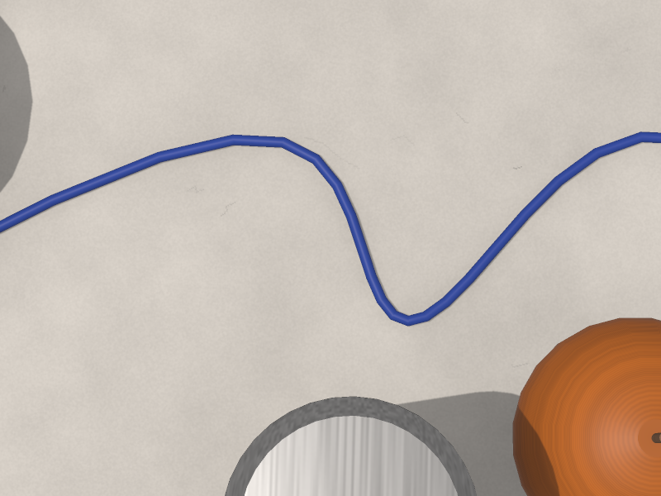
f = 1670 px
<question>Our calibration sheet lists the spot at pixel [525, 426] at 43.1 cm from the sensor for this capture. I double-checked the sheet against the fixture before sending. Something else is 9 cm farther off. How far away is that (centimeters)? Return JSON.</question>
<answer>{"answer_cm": 52.1}</answer>
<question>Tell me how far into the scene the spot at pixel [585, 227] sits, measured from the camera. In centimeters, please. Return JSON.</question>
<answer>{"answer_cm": 47.8}</answer>
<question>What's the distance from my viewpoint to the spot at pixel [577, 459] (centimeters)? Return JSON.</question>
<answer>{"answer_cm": 41.6}</answer>
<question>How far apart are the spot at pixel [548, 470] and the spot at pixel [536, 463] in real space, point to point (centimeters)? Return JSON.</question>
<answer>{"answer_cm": 0.5}</answer>
